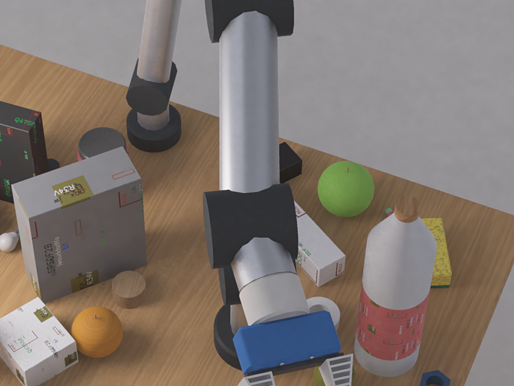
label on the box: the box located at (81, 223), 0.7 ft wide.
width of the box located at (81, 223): 0.7 ft
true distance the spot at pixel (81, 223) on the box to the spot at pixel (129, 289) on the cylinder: 0.5 ft
